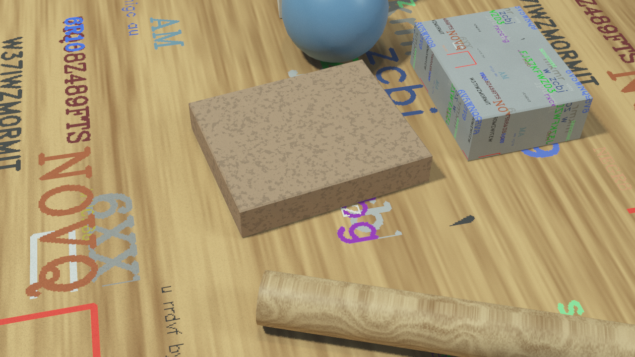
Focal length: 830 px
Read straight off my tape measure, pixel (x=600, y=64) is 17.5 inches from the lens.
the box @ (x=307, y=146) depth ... 14.7 inches.
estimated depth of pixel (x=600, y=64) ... 17.5 inches.
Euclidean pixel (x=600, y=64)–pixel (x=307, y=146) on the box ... 7 inches.
